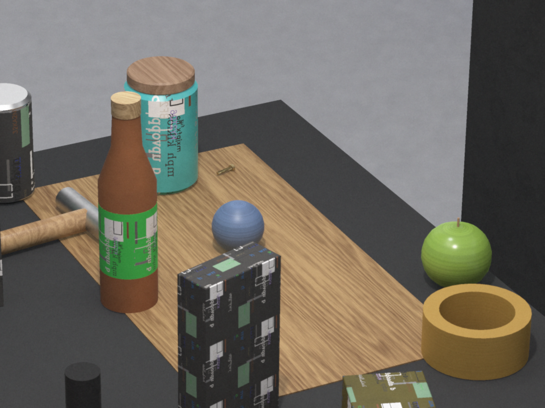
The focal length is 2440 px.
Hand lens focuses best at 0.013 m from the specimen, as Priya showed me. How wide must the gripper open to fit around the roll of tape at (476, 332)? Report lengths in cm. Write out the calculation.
Distance ≈ 241.6 cm
Edge pixels: (422, 328), (529, 335)
Span in pixels = √((529 − 422)² + (335 − 328)²) = 107 px
True span = distance × span in pixels ÷ focal length = 241.6 × 107 ÷ 2440 = 10.6 cm
